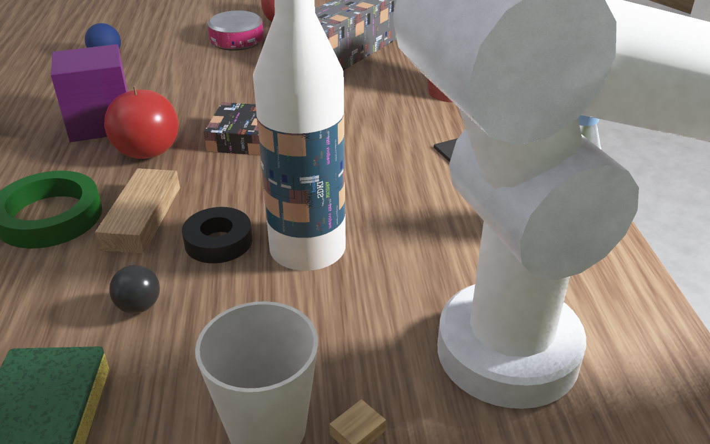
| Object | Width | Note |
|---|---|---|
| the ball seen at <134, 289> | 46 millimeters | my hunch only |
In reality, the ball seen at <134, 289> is 41 millimeters wide.
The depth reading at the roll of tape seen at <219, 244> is 672 millimeters.
